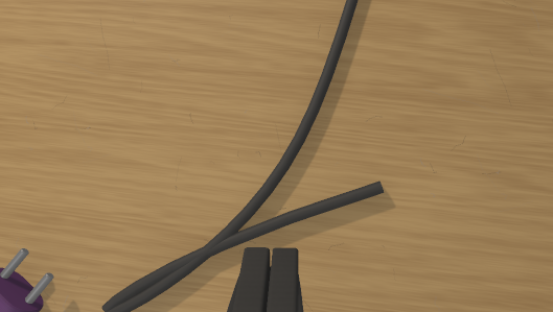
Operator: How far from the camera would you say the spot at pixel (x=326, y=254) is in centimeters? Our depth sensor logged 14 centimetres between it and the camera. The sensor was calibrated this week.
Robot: 14 centimetres
